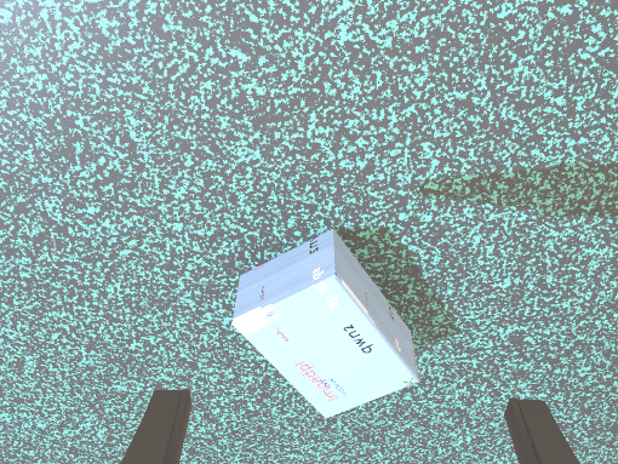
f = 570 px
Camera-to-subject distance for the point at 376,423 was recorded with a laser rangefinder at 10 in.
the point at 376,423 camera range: 10 in
